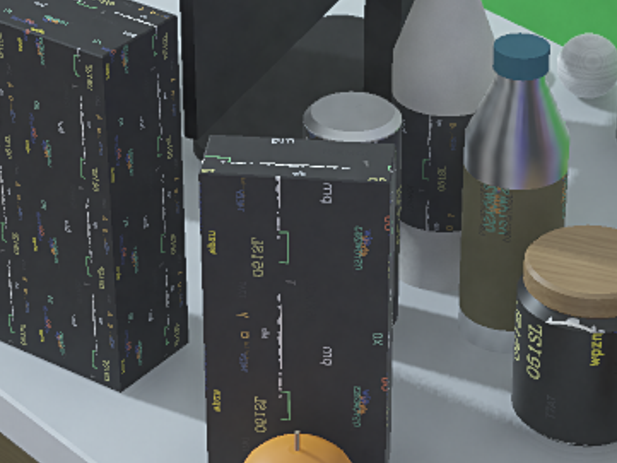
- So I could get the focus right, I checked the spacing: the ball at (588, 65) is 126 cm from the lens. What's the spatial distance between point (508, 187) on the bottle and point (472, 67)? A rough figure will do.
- It comes to 7 cm.
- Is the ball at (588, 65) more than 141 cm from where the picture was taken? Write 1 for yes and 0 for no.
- 0
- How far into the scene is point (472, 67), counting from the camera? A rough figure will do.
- The camera is 106 cm from point (472, 67).
